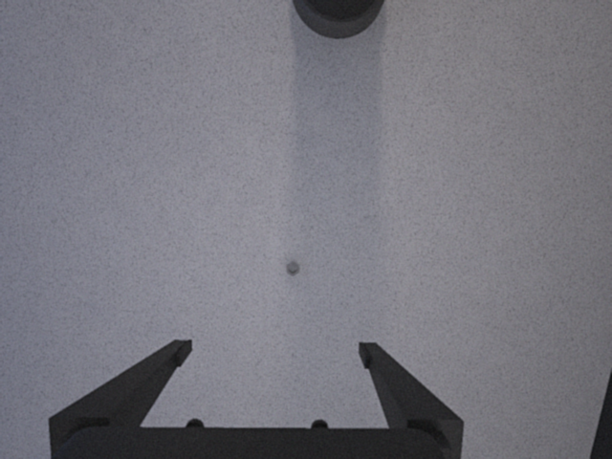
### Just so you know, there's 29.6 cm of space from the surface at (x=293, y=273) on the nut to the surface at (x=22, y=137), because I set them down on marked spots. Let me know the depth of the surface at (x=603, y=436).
roughly 43 cm

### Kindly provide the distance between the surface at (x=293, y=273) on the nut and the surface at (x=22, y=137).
29.6 cm

